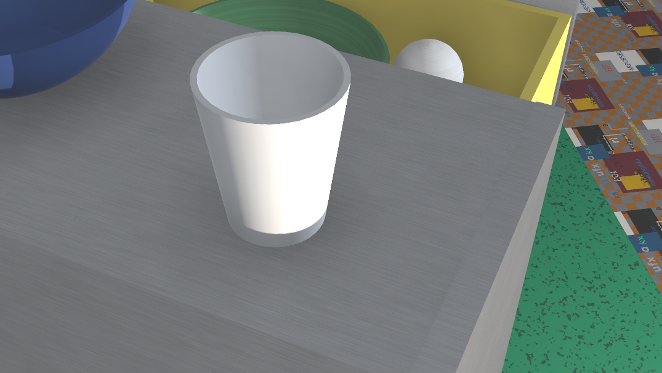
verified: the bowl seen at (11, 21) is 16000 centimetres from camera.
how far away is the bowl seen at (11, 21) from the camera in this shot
About 55.1 centimetres, going by the photo. Is 16000 centimetres a typo?

